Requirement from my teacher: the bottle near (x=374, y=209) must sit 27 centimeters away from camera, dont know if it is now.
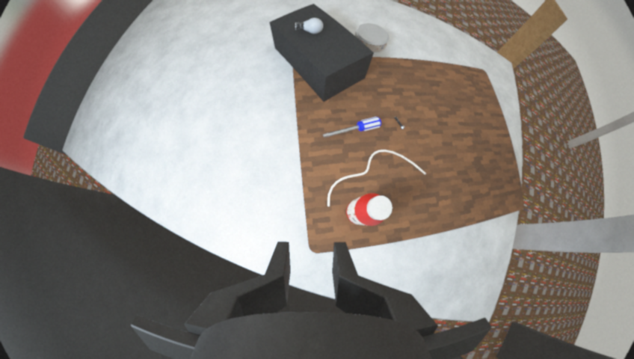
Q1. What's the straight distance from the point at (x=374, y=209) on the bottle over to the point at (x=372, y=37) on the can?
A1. 42.7 centimeters

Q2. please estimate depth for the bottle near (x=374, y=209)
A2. 26.6 centimeters

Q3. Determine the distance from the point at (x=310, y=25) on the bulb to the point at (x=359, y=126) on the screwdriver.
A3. 22.2 centimeters

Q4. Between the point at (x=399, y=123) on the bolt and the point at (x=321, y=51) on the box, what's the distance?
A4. 21.4 centimeters

